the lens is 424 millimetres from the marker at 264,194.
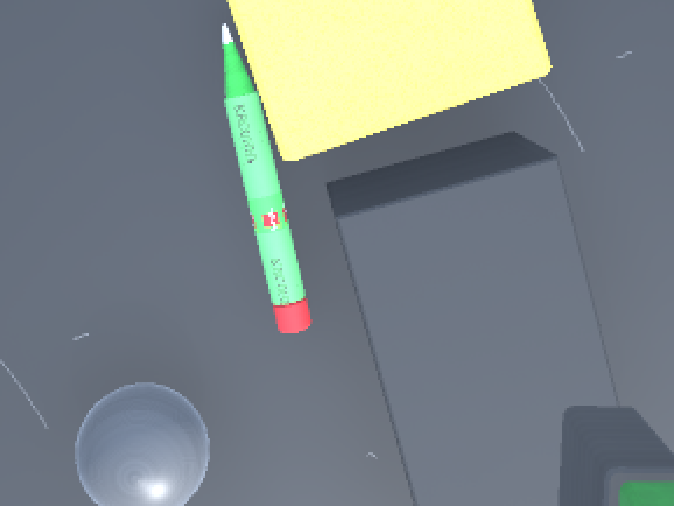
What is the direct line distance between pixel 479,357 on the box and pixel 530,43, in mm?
112 millimetres
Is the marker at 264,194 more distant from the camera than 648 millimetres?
no
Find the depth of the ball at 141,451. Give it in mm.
Depth: 407 millimetres.
